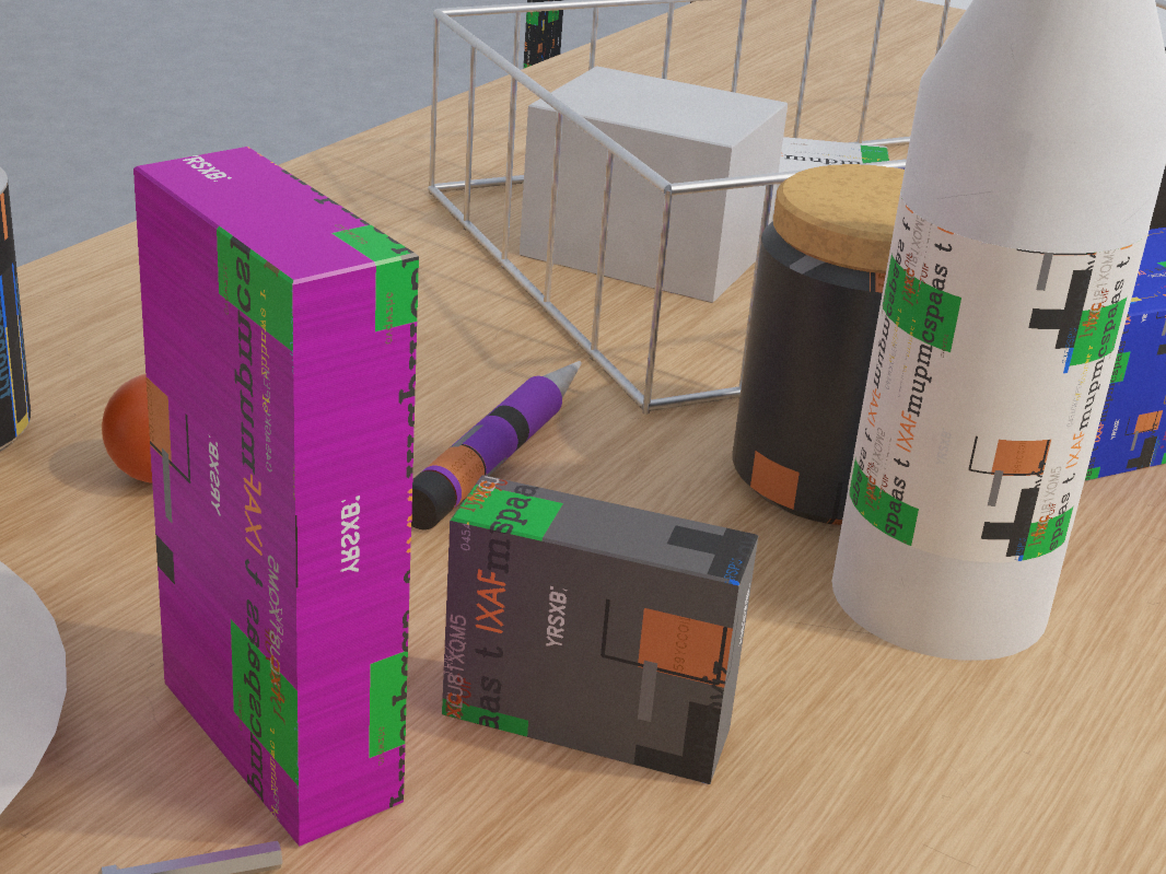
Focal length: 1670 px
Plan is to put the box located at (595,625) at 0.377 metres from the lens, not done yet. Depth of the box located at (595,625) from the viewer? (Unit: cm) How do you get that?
Real size ≈ 8.9 cm
Edges: (446, 597), (738, 660)
Apparent size = √((738 − 446)² + (660 − 597)²) = 299 px
Distance = focal length × real size ÷ apparent size = 1670 × 8.9 ÷ 299 = 49.7 cm
